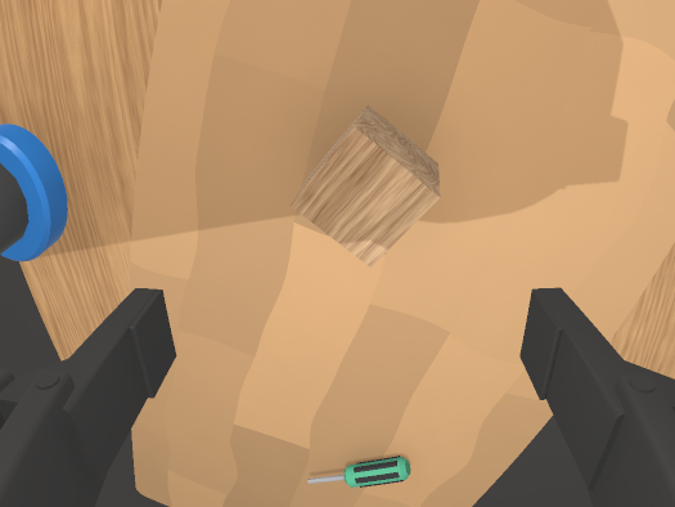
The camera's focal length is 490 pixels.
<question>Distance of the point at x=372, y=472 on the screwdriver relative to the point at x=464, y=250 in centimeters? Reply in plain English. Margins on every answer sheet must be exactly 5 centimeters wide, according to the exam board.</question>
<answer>Straight-line distance, the point at x=372, y=472 on the screwdriver to the point at x=464, y=250: 17.9 cm.</answer>
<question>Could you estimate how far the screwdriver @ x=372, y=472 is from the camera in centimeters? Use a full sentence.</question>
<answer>Measured from the camera, the screwdriver @ x=372, y=472 is 32 cm away.</answer>
